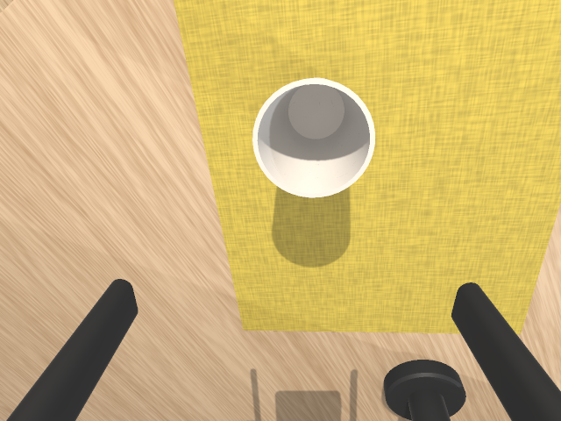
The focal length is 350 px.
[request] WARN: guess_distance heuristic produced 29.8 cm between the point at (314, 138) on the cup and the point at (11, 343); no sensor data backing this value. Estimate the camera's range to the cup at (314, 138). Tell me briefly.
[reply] Close to 28.9 cm.
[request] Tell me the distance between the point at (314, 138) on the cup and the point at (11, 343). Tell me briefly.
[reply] It's about 50.4 cm.
